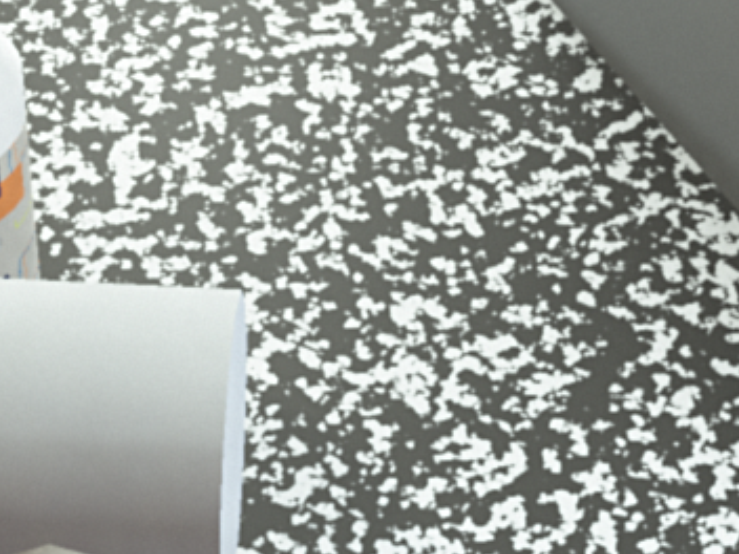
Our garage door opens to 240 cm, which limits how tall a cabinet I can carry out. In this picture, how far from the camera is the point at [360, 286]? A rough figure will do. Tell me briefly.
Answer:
Estimated at 100 cm.
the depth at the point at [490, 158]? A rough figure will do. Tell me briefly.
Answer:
The camera is 105 cm from the point at [490, 158].
